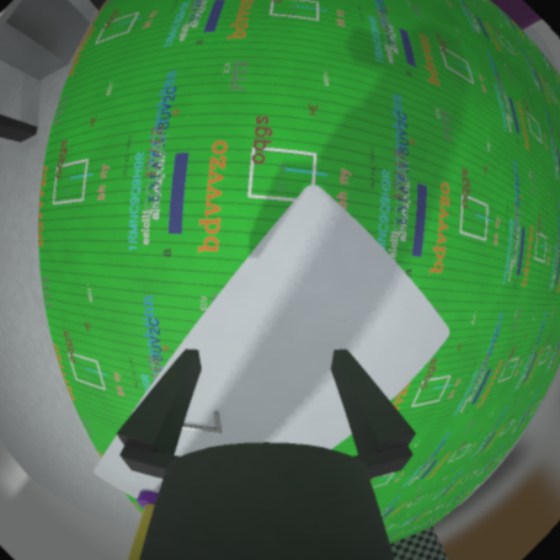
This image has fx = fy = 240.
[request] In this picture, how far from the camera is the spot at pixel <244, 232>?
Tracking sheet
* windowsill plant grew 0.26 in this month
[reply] Approximately 6.3 in.
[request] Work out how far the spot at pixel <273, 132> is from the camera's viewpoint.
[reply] Approximately 5.8 in.
